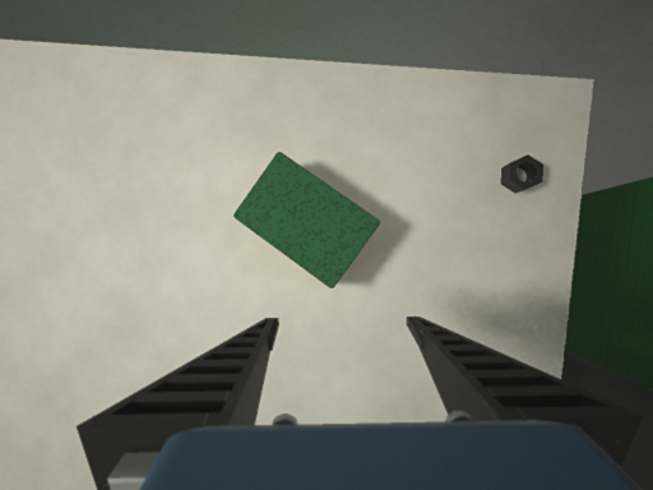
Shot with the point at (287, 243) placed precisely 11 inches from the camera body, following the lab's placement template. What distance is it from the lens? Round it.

11 inches

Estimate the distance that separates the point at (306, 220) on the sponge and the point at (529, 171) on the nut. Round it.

10 inches

